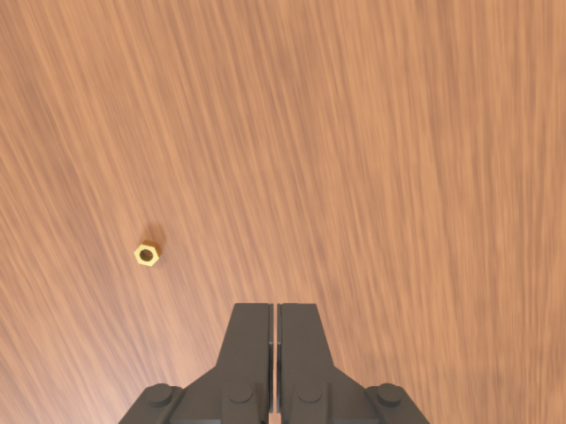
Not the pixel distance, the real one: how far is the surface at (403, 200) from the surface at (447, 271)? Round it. ~6 cm
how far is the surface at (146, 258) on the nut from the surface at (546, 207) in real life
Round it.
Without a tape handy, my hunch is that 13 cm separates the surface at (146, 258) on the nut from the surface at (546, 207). Estimated: 23 cm.
